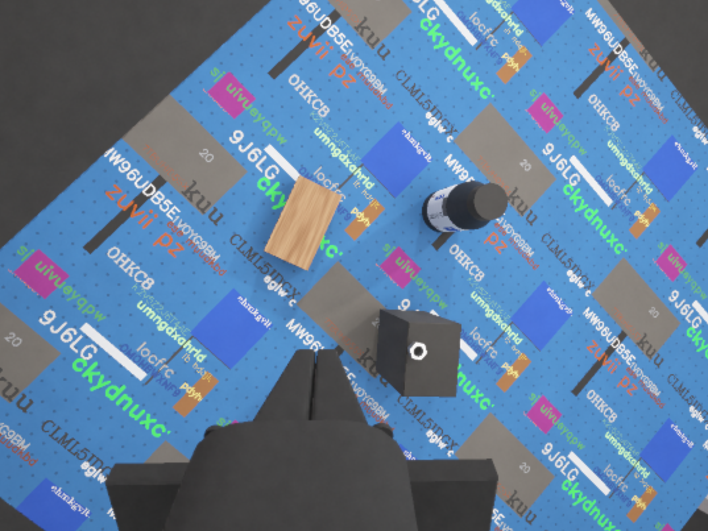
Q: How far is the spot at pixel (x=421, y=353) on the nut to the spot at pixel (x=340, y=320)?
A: Approximately 4.1 in.
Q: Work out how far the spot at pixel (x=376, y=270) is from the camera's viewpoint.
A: Approximately 18.2 in.
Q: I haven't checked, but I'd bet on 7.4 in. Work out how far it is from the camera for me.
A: Approximately 18.2 in.
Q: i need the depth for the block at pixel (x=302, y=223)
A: Approximately 16.6 in.
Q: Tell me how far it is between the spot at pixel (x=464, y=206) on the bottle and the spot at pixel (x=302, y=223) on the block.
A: Approximately 5.7 in.
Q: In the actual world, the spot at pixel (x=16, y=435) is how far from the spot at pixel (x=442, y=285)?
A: Approximately 16.2 in.
